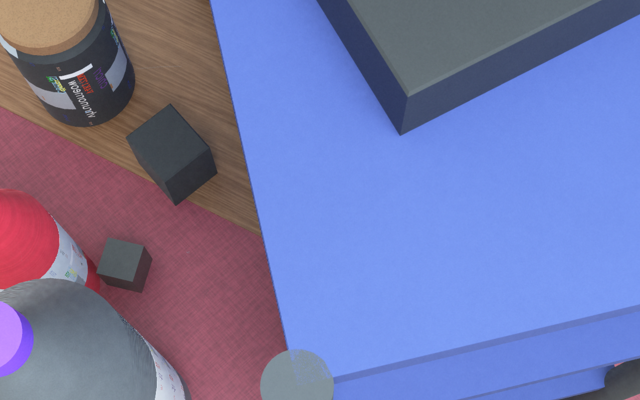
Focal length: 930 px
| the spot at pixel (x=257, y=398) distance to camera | 27 inches |
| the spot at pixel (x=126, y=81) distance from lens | 29 inches |
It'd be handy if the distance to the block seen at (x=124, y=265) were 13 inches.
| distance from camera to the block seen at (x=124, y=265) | 27 inches |
